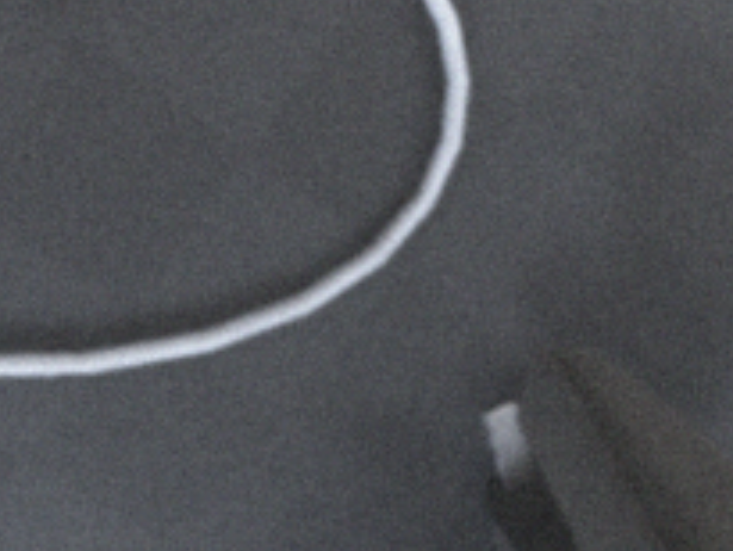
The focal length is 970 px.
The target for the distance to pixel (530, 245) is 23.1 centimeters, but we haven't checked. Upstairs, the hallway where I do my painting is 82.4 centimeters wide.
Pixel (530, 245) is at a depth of 19.7 centimeters.
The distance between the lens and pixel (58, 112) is 16.6 centimeters.
